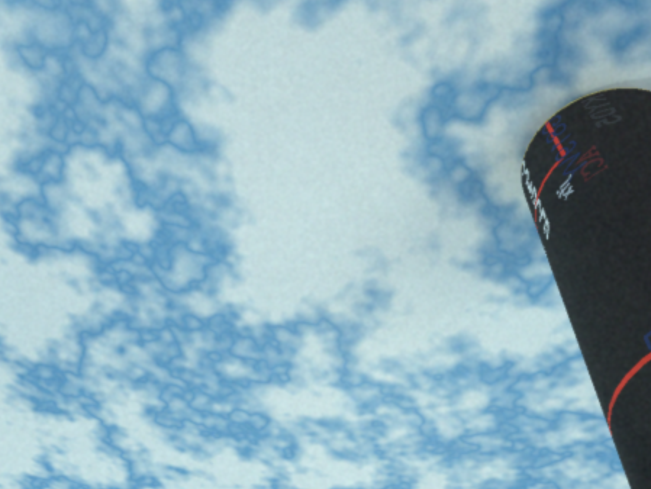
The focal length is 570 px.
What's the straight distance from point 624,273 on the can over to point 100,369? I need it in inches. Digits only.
9.7
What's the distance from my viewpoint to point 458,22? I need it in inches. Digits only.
6.9
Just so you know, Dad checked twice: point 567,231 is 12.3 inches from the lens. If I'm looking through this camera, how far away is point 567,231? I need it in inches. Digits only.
12.3
